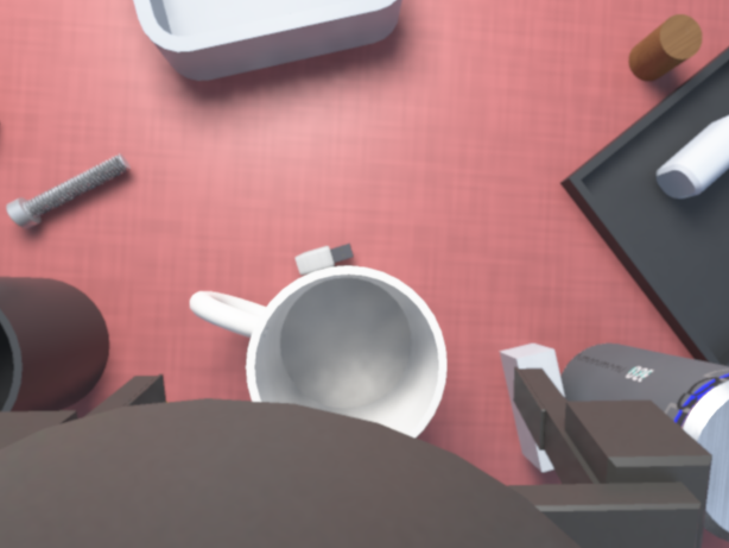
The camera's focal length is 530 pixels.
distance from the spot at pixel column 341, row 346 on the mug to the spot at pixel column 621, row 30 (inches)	10
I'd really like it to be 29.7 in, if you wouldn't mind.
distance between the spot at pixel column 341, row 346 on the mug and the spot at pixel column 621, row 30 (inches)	10
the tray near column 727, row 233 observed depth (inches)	12.4
